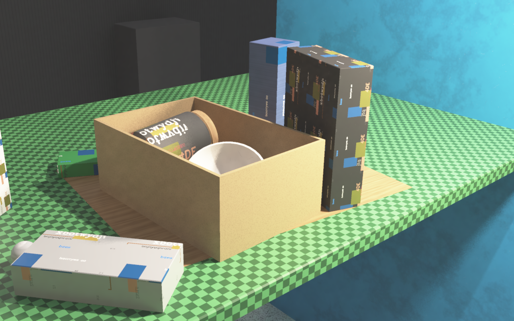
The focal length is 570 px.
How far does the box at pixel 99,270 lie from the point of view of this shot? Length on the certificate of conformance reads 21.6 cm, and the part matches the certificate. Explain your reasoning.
True size = 21.6 cm, as given
Edges: (13, 262), (180, 278)
Apparent size = sqrt((180 - 13)^2 + (278 - 262)^2) = 168 px
Depth = focal length * true size / apparent size = 570 * 21.6 / 168 = 73.3 cm
